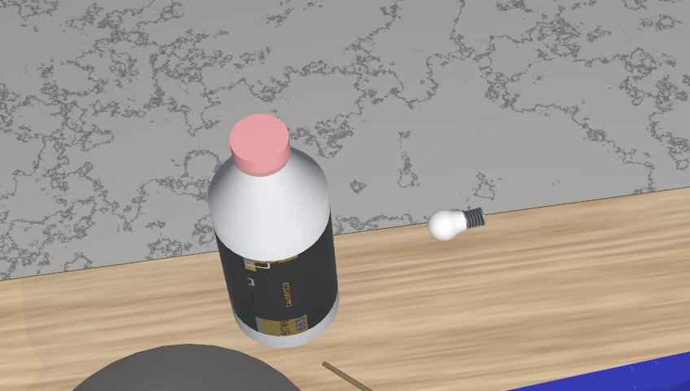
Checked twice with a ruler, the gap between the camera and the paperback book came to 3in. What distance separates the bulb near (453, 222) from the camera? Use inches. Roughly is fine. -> I'd say 34in.
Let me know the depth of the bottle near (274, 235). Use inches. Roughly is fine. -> The camera is 29in from the bottle near (274, 235).
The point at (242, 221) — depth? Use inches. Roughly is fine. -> That's 29in.
